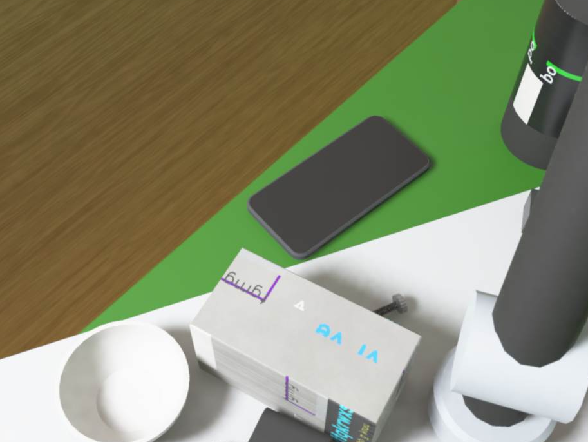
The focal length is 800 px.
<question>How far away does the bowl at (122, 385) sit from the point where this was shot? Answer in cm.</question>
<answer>53.8</answer>
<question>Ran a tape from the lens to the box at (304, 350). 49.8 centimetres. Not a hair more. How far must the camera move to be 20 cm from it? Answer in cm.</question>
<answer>29.8</answer>
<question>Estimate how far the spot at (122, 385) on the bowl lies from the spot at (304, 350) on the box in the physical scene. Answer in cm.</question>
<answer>14.4</answer>
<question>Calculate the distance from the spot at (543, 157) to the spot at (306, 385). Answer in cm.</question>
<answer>29.7</answer>
